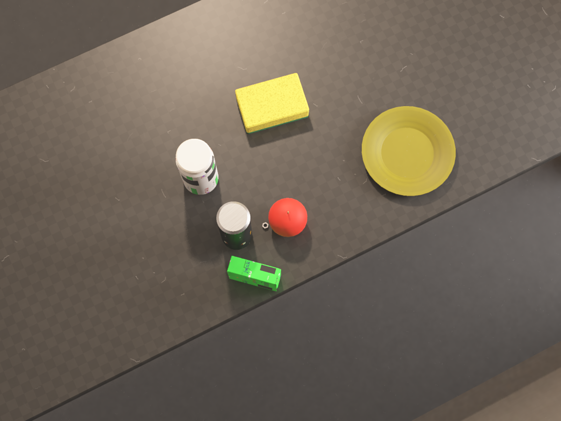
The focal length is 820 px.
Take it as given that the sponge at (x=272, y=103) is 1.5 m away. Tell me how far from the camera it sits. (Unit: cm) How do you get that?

Depth = 150.0 cm (from the question)
There's nothing to calculate: the depth is 150.0 cm.
